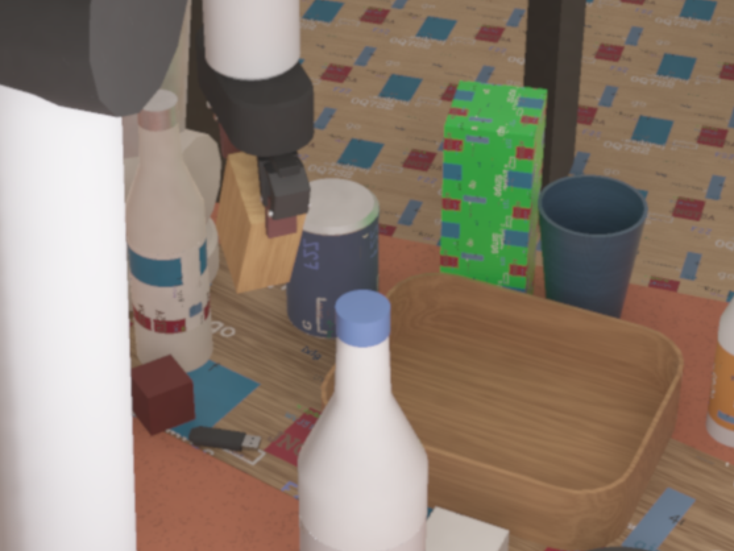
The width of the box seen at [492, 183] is 0.07 m.
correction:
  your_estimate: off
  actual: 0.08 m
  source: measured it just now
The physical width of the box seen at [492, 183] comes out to 0.08 m.
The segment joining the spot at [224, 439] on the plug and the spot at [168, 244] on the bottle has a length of 0.16 m.
